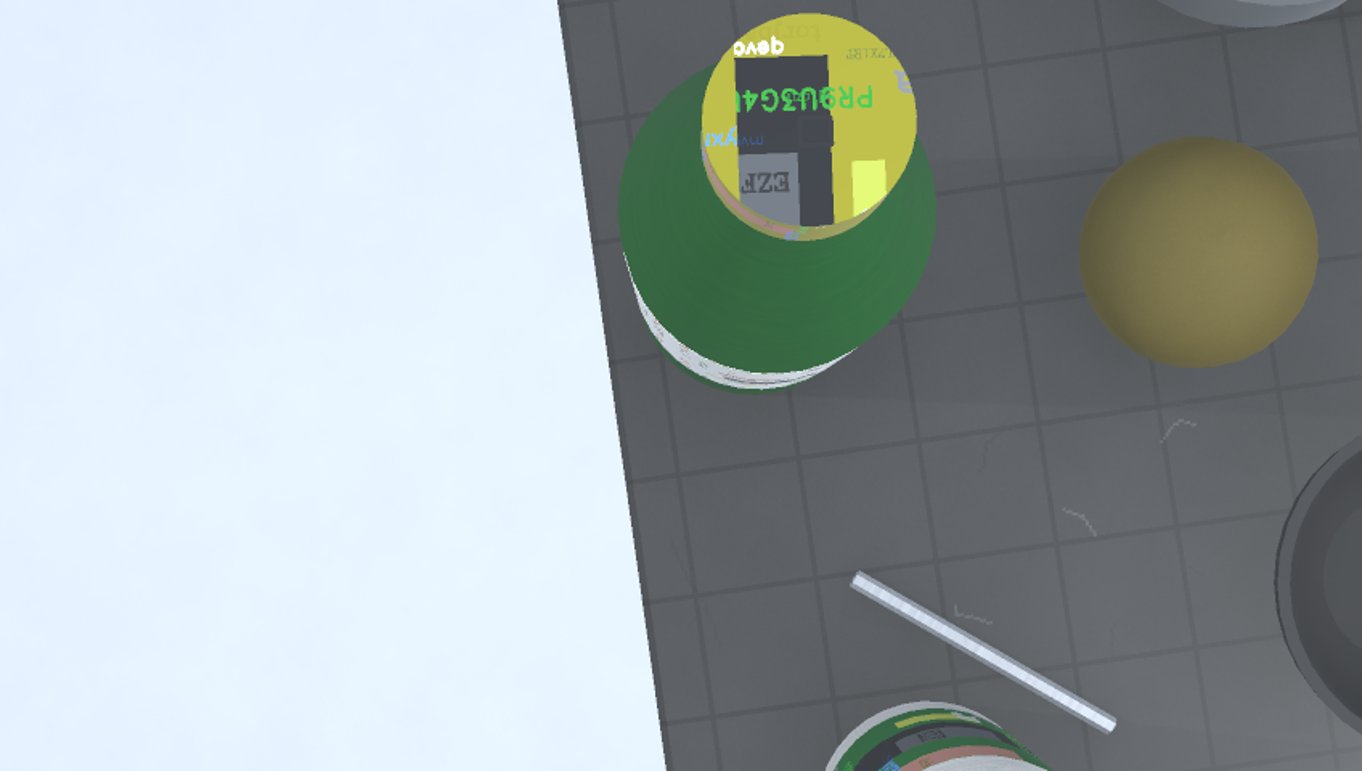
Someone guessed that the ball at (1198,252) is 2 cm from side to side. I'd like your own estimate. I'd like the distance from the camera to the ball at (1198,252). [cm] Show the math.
True size ~ 5.5 cm
Endpoints: (1080, 252), (1317, 252)
Size in the image = 1317 - 1080 = 237 px
Focal length ~ 1910 px
Distance from the camera = focal length * true size / size in the image = 1910 * 5.5 / 237 = 44.3 cm
